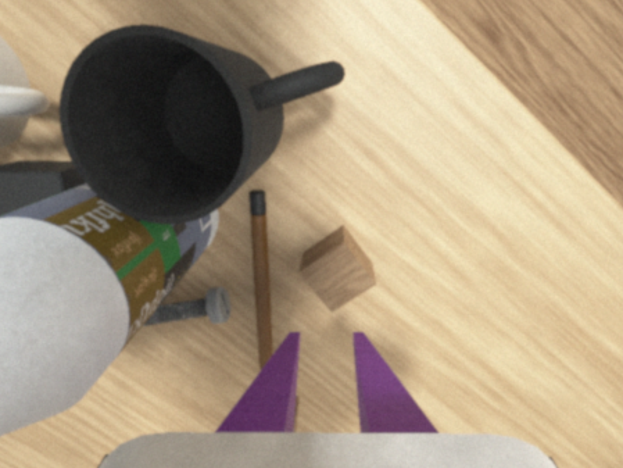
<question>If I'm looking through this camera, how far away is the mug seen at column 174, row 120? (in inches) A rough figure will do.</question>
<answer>9</answer>
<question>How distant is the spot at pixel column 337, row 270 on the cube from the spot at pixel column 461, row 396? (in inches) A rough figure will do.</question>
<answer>6</answer>
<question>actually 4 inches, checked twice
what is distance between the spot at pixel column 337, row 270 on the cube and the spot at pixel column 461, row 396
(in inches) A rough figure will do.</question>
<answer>4</answer>
